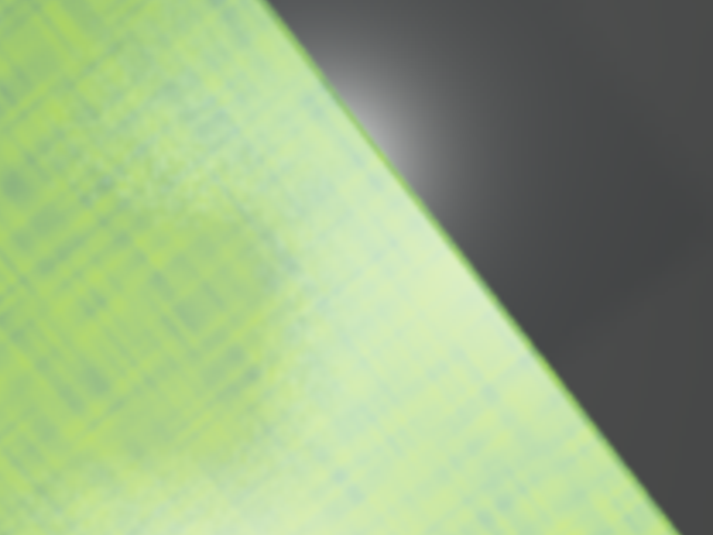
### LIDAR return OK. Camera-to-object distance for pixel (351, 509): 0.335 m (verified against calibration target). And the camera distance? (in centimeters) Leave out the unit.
33.5

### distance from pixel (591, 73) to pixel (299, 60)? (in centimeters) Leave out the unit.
74.5

